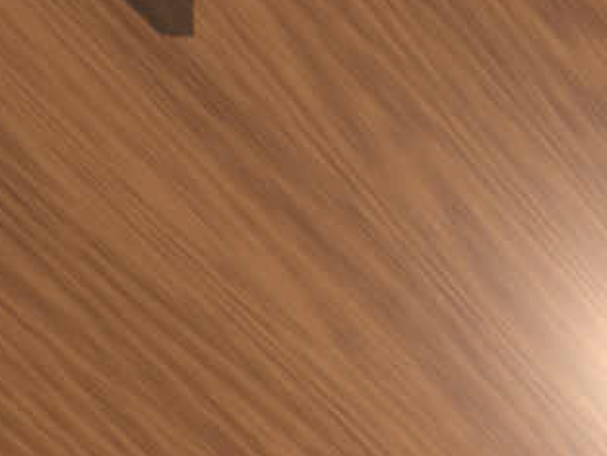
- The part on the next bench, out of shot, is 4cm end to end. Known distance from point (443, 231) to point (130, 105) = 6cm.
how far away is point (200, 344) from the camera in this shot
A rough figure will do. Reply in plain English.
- The depth is 17cm.
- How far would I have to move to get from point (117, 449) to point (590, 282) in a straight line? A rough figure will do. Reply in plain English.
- Straight line: 10cm.
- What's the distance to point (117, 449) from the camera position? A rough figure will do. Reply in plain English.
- The depth is 18cm.
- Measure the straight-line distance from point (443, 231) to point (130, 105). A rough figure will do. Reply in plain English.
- It comes to 6cm.
